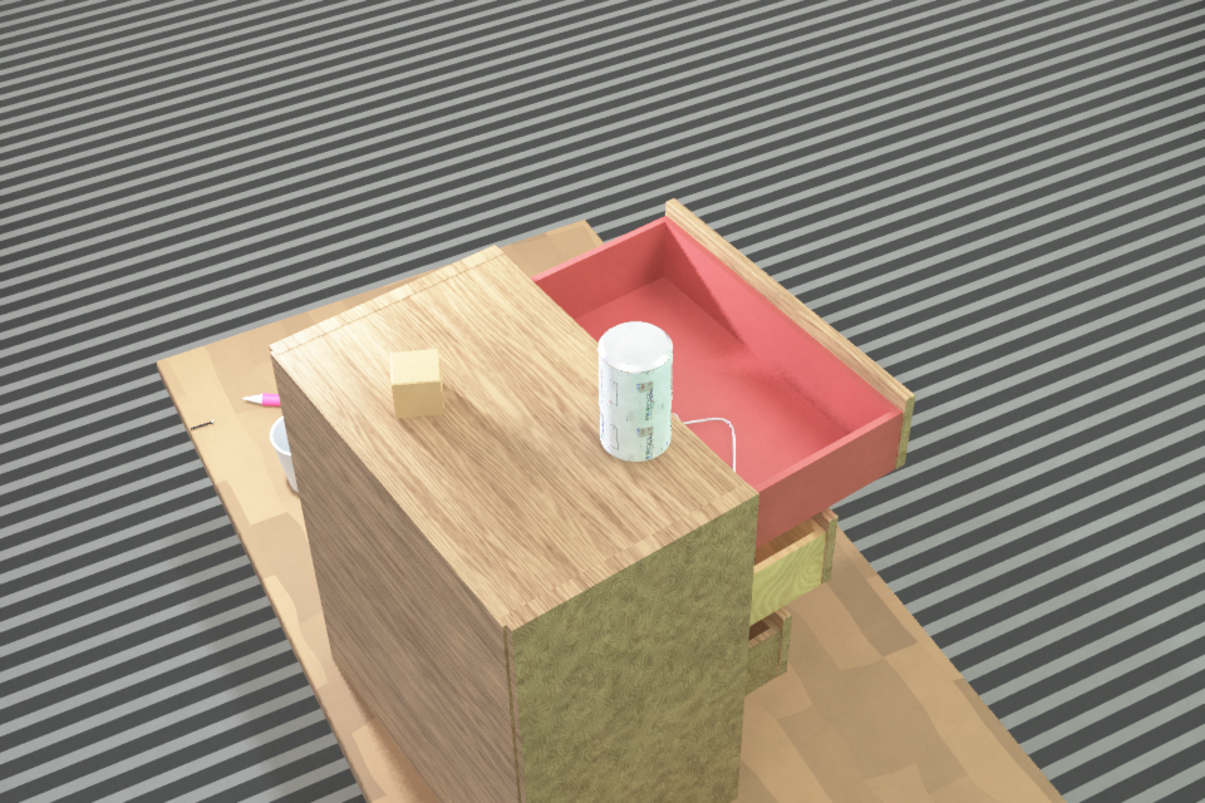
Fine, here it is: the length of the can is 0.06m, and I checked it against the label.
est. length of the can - 0.06m
